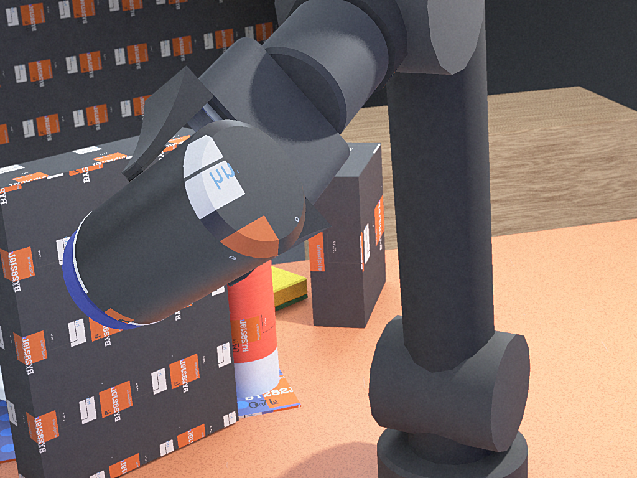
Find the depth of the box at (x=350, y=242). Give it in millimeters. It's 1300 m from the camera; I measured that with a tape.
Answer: It looks closer to 1251 millimetres, so I'd double-check that 1300 m.
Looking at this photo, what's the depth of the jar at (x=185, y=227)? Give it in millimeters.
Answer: 498 millimetres
